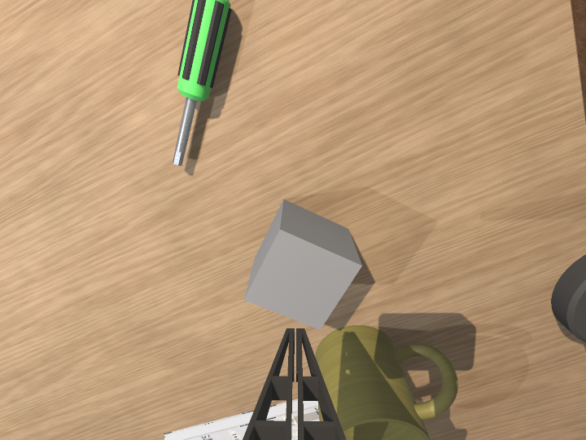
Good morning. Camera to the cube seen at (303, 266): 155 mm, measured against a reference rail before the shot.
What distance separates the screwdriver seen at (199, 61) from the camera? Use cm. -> 14.7 cm
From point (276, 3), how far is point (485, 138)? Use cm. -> 13.1 cm
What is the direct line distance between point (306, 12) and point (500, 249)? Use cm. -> 18 cm
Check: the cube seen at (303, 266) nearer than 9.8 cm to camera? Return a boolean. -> False
